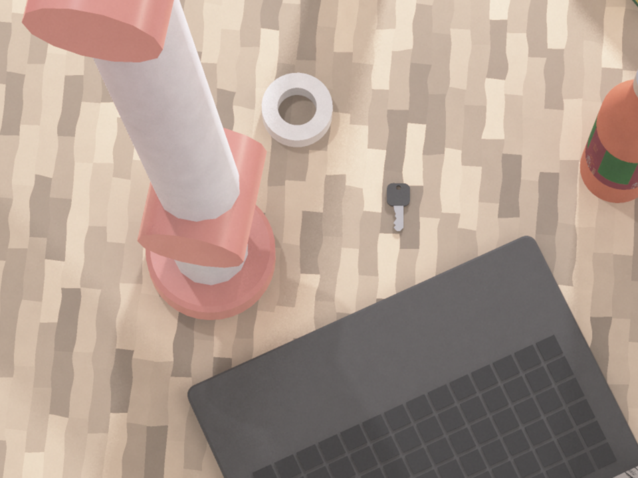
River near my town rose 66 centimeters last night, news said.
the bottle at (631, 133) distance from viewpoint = 180 centimeters
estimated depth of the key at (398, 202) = 195 centimeters
